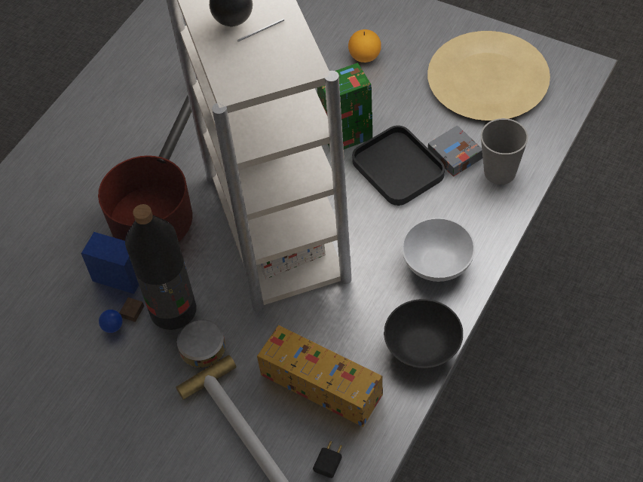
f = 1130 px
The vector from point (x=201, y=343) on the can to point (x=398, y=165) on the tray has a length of 0.56 m.
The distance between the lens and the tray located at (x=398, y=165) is 2.28 m.
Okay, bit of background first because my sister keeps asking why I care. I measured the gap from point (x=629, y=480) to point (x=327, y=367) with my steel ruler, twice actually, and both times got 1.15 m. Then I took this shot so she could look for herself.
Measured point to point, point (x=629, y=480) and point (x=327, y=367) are 1.15 m apart.
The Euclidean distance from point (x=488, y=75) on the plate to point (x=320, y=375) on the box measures 0.83 m.
